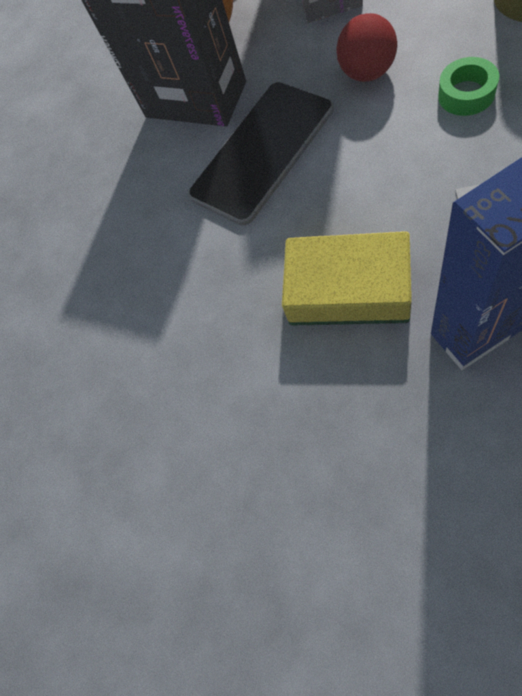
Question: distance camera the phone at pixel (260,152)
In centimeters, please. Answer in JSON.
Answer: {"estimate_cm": 52.6}

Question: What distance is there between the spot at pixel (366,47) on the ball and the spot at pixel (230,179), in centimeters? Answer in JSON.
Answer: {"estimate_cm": 16.8}

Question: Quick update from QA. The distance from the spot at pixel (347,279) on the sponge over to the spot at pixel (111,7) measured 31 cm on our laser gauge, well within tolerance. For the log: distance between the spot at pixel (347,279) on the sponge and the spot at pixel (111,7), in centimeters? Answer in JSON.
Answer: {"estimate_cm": 31}

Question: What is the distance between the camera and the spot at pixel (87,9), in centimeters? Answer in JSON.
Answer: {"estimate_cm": 47.9}

